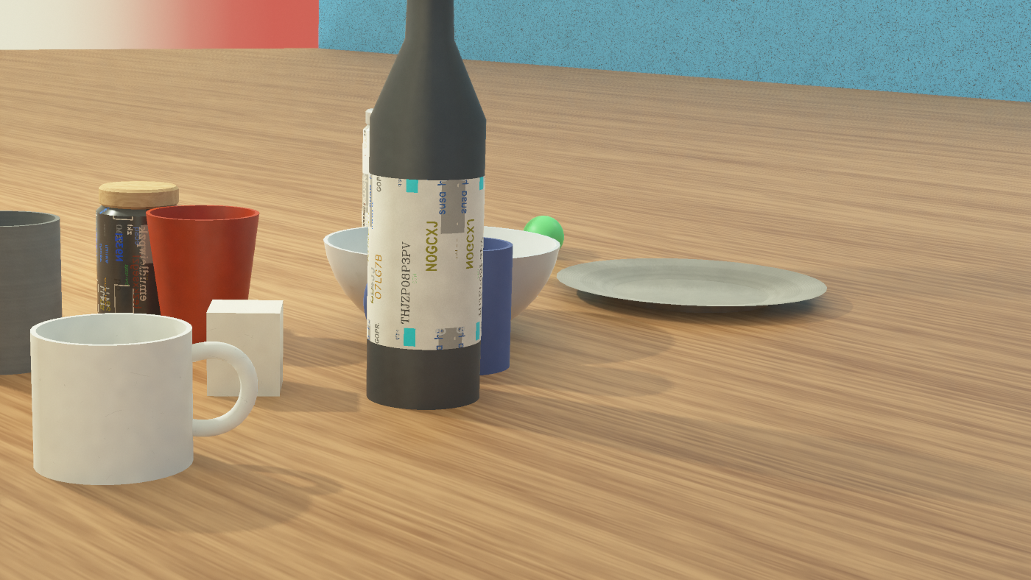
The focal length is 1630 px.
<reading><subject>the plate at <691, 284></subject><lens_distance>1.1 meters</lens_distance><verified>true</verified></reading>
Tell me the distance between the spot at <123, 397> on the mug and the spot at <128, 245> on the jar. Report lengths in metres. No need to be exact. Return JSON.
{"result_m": 0.29}

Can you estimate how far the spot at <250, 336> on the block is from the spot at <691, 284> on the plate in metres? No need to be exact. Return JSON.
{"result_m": 0.41}

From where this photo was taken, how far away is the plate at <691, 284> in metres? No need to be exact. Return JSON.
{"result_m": 1.1}

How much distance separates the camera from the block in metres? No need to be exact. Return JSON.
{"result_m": 0.78}

